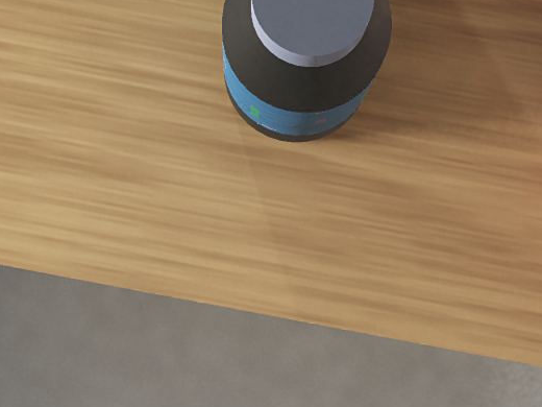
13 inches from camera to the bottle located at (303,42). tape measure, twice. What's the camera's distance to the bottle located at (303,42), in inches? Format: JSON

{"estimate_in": 13}

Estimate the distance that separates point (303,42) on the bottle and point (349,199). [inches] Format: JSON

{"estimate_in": 3.9}

